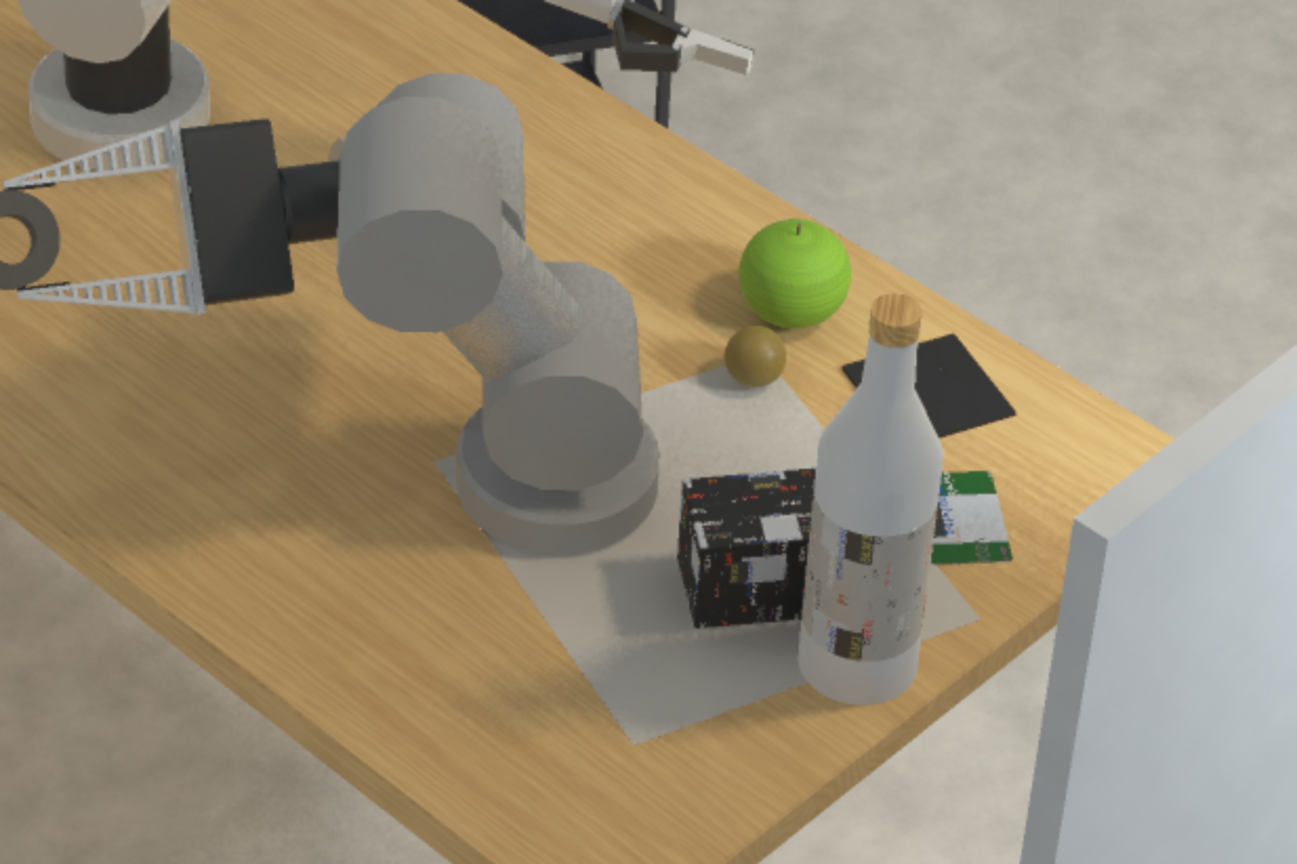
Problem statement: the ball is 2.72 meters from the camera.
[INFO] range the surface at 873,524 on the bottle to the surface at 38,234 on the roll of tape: 0.56 meters
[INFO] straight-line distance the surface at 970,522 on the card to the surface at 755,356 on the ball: 0.19 meters
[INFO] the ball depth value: 2.72 meters
